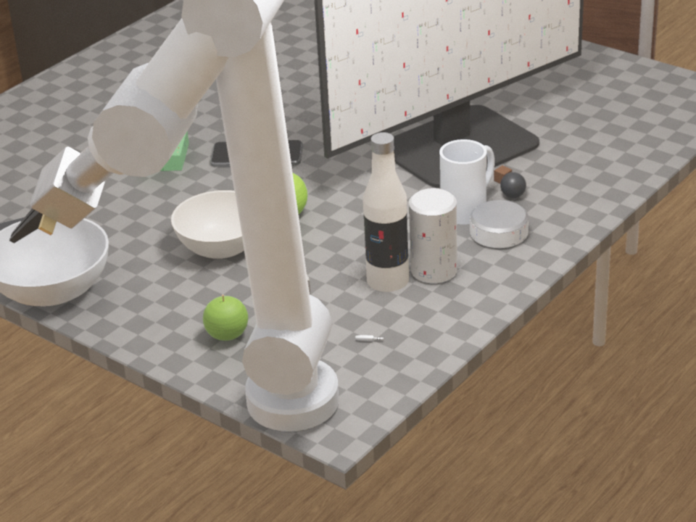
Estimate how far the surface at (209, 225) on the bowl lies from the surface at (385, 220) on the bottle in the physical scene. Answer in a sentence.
I'd say 1.1 feet.
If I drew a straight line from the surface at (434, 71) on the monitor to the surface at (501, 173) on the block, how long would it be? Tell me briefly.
Roughly 0.6 feet.
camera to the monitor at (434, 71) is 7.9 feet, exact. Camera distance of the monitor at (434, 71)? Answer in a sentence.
That's given as 7.9 feet.
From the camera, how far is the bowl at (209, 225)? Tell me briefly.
7.7 feet from the camera.
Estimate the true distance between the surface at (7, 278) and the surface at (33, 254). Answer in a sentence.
I get 0.2 feet.
